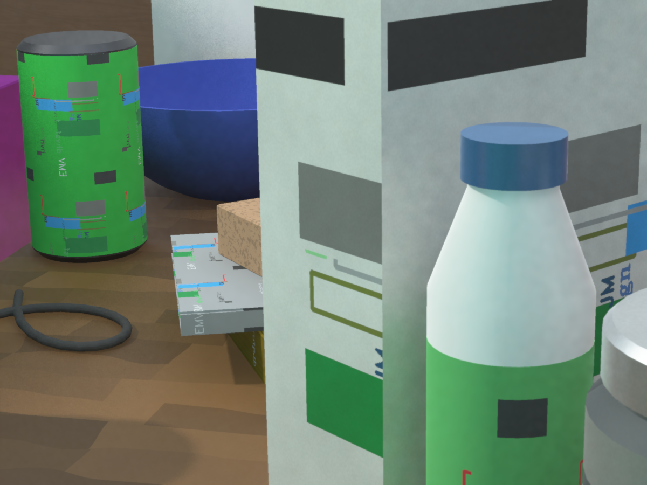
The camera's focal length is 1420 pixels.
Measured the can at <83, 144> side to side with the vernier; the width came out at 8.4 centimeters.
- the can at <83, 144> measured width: 8.4 centimeters
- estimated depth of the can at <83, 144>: 100.1 centimeters
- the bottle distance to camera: 50.3 centimeters
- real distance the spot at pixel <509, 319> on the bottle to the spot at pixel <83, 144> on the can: 55.9 centimeters
